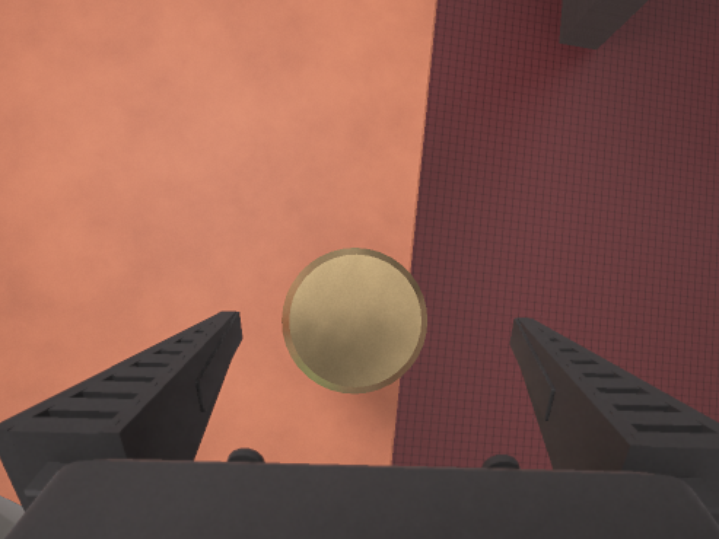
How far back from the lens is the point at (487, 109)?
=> about 1039 mm
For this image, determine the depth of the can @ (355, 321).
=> about 225 mm
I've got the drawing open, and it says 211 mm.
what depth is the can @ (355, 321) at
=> 211 mm
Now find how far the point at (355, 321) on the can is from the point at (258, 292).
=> about 120 mm
